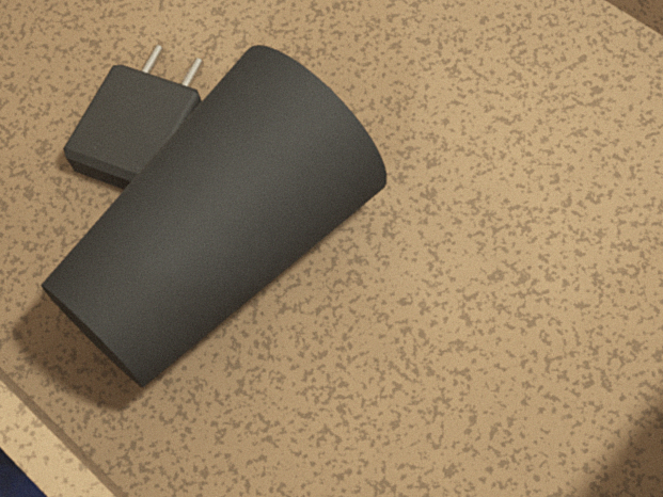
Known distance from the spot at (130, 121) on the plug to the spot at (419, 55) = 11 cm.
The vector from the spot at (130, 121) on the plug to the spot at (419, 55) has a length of 11 cm.
